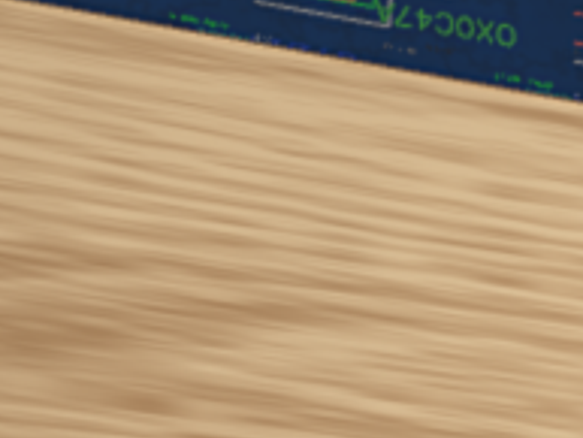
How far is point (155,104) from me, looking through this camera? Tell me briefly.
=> Maybe 290 millimeters.
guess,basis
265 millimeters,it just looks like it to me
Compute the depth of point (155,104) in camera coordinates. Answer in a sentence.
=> Point (155,104) sits about 290 millimeters away.
